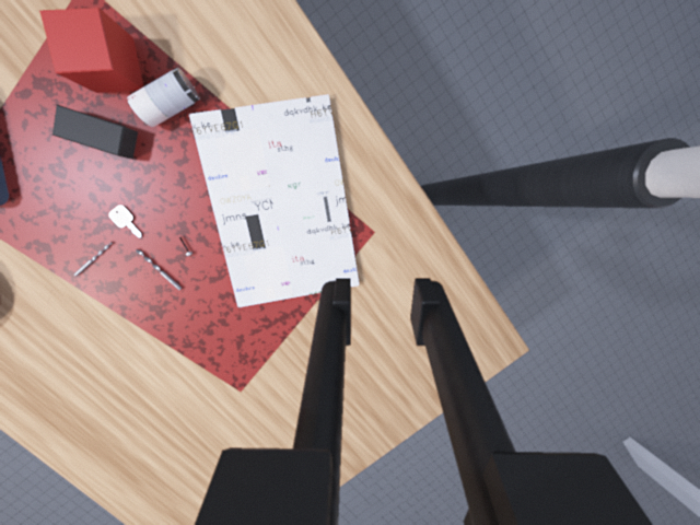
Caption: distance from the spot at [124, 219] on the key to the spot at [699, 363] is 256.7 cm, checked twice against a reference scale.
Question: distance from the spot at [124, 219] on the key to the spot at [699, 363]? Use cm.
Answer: 256.7 cm

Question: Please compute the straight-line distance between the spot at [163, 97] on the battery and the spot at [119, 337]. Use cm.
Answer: 29.8 cm

